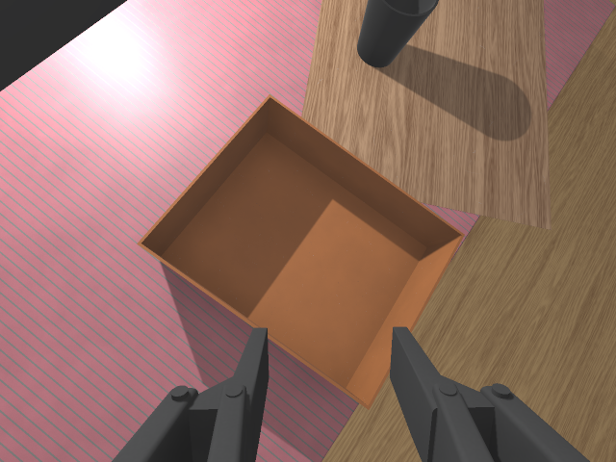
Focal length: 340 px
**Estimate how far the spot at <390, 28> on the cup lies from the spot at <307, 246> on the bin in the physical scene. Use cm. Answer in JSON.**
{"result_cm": 29}

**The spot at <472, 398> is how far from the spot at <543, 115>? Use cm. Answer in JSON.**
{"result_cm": 58}

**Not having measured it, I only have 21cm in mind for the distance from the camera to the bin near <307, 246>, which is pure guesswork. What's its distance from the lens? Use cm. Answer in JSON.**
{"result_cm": 41}

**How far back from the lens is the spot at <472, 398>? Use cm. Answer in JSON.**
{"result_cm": 10}

